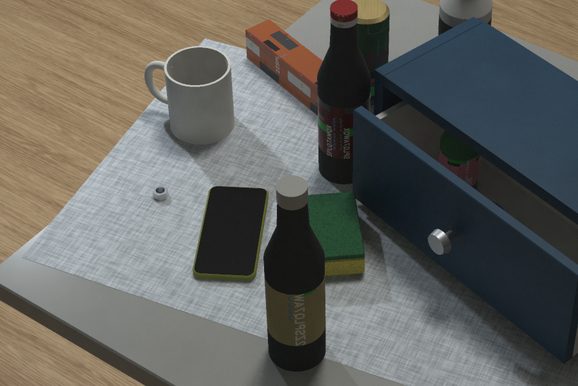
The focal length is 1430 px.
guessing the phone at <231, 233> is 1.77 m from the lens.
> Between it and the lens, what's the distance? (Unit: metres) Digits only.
1.61
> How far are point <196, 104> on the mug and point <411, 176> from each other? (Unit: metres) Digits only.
0.31
